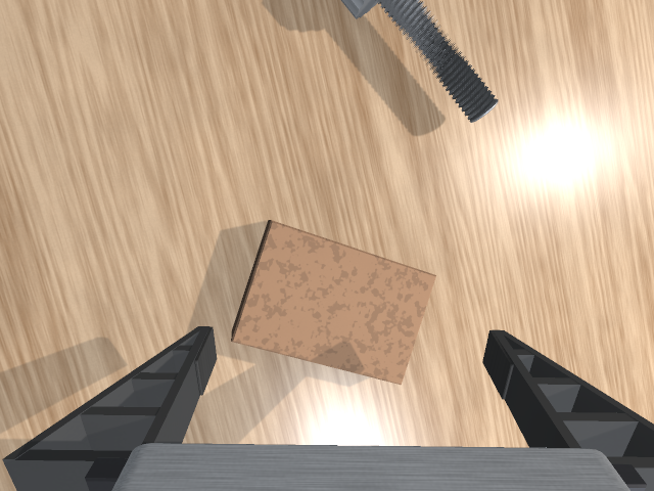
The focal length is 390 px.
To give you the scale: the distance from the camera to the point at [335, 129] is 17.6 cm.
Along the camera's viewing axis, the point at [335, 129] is 17.6 cm out.
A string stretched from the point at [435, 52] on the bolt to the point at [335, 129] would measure 5.2 cm.
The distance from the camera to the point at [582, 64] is 20.3 cm.
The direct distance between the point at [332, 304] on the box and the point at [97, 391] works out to 10.3 cm.
